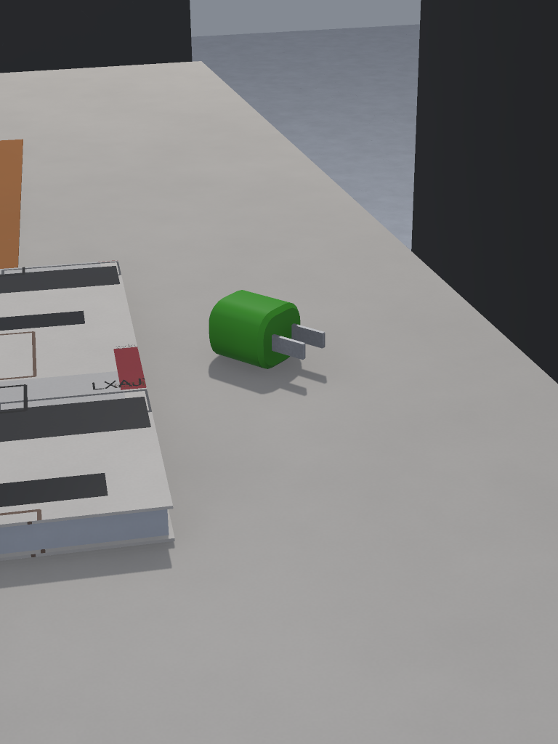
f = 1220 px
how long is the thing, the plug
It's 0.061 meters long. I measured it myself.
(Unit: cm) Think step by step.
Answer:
True size ≈ 6.1 cm (your figure)
There's nothing to calculate: the length is 6.1 cm.
